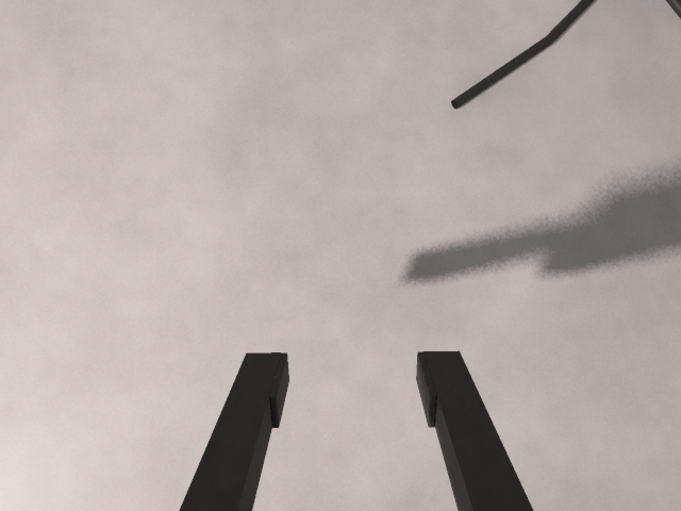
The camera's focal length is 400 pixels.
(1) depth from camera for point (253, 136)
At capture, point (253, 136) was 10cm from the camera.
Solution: 10cm
